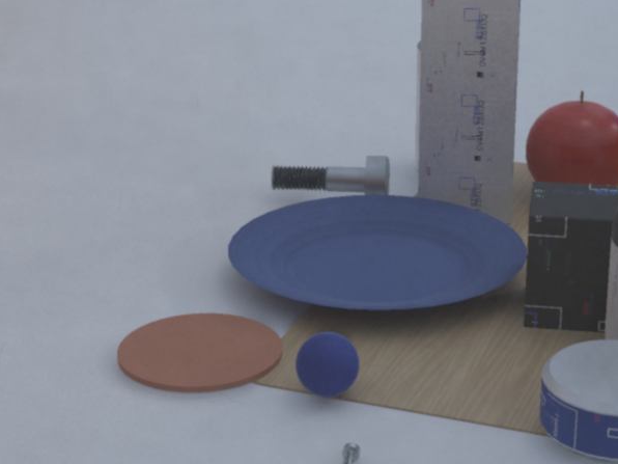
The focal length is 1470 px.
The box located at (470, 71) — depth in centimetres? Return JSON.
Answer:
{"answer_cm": 105.4}
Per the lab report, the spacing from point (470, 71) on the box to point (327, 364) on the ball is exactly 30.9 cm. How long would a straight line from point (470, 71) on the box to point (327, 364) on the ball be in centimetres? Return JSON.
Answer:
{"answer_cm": 30.9}
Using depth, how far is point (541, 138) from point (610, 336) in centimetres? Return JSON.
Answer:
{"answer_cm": 27}
